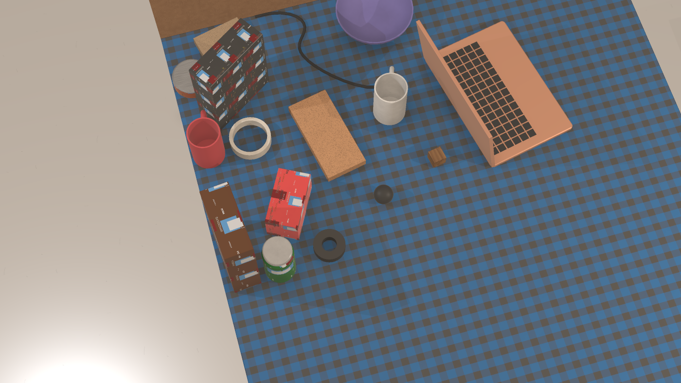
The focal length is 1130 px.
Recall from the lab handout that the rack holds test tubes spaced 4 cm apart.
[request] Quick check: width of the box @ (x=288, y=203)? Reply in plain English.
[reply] Width-wise, the box @ (x=288, y=203) comes in at 8 cm.
